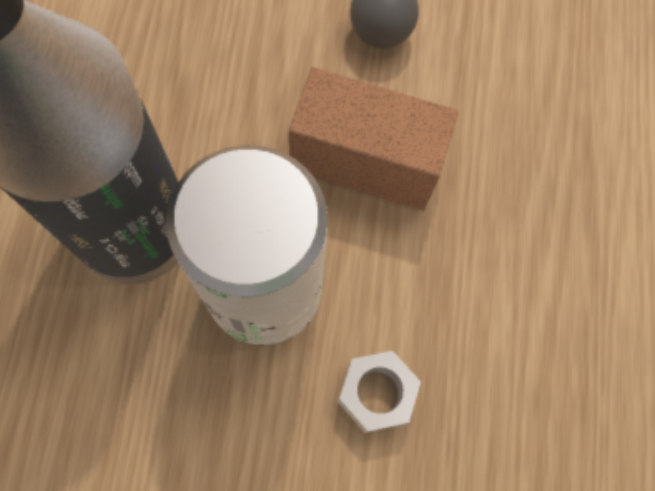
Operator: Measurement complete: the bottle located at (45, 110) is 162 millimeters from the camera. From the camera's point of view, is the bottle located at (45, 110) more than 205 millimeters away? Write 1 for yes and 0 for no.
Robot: 0
